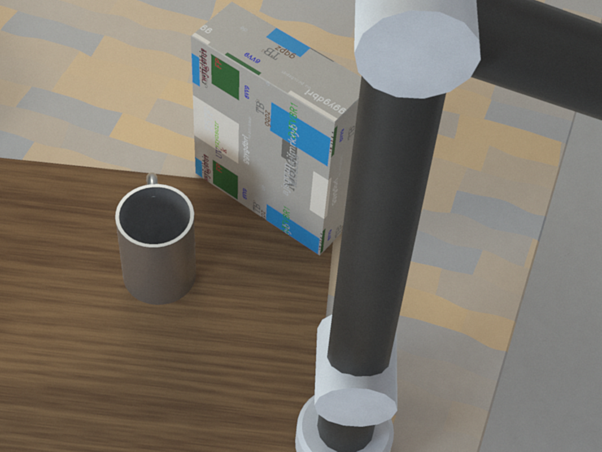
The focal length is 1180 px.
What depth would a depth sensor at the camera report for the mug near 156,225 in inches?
~43.1 in.

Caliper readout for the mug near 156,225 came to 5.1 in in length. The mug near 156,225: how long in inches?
5.1 in.

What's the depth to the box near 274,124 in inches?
~43.4 in.

